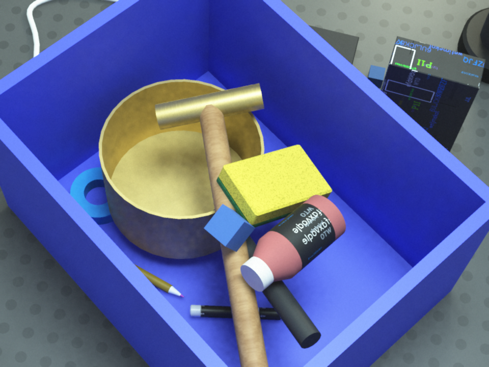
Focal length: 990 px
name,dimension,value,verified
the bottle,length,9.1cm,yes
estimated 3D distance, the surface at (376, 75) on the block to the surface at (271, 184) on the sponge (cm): 24.2
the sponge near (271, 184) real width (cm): 5.5
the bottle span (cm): 9.1
